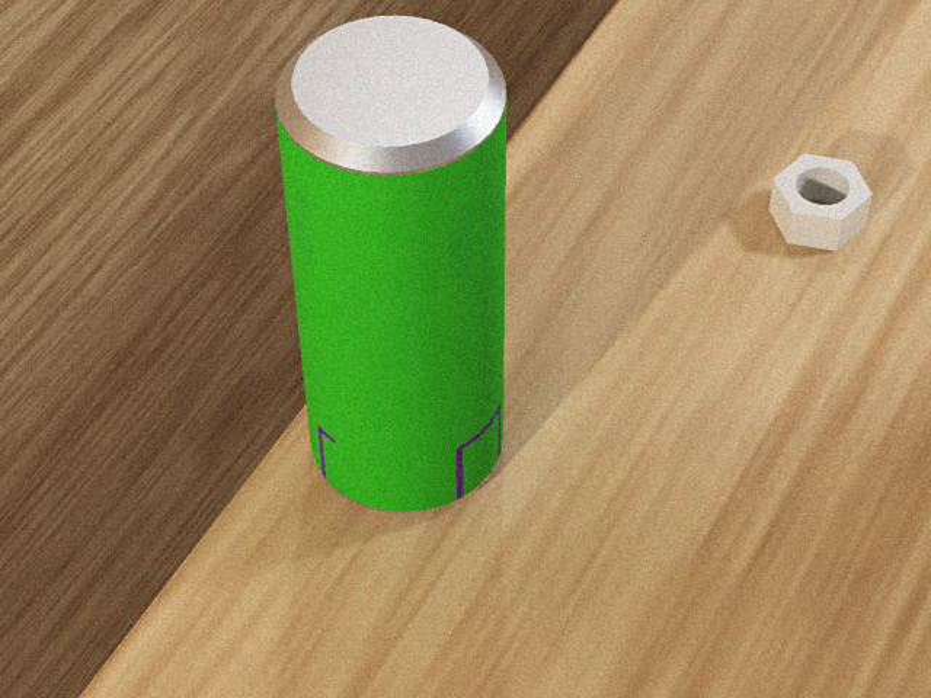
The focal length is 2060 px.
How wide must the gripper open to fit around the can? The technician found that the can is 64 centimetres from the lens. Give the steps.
Distance from the camera ≈ 64.0 cm (your figure)
Edge pixels: (293, 264), (504, 264)
Span in pixels = 504 - 293 = 211 px
True span = distance from the camera * span in pixels / focal length = 64.0 * 211 / 2060 = 6.6 cm
